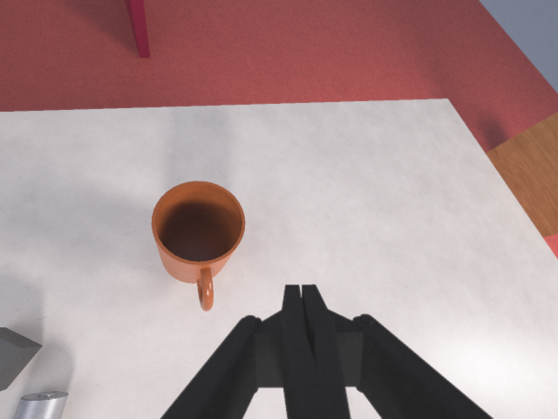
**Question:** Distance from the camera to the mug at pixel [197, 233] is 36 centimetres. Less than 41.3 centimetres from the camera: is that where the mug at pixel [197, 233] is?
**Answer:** yes

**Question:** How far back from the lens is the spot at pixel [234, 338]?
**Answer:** It's 8.8 centimetres away.

